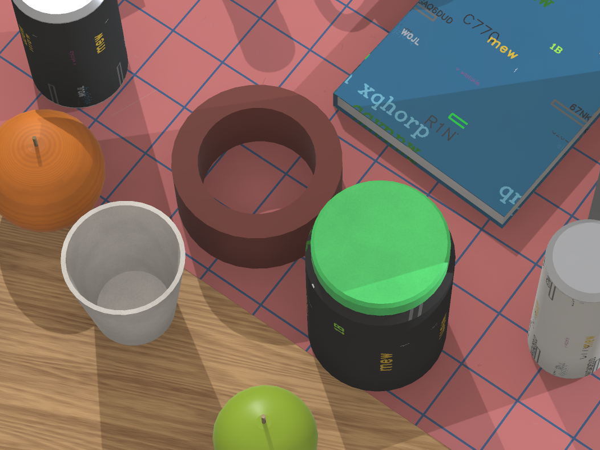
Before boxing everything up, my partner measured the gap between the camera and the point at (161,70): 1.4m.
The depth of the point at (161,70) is 1.4m.
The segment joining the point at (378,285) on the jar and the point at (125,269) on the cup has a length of 0.21m.
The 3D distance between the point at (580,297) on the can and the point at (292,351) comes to 0.21m.
